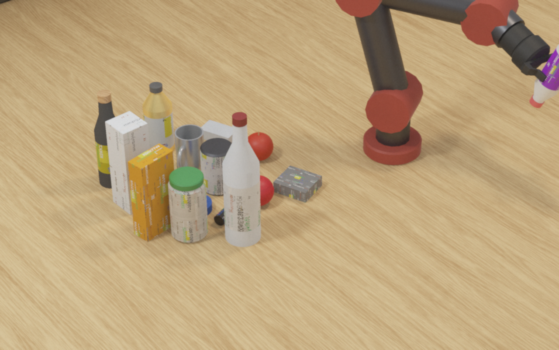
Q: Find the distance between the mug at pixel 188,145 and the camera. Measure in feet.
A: 9.4 feet
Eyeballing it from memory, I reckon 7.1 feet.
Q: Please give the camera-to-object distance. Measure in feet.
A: 9.4 feet
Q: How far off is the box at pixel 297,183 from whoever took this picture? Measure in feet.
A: 9.3 feet
